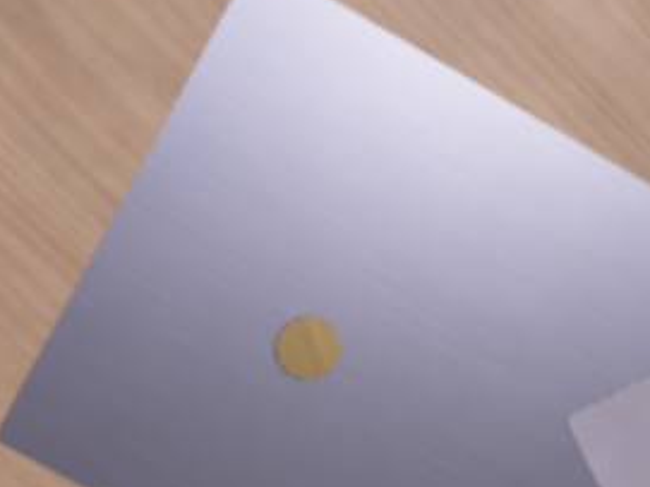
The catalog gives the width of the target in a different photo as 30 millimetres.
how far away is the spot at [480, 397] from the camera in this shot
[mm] About 421 millimetres
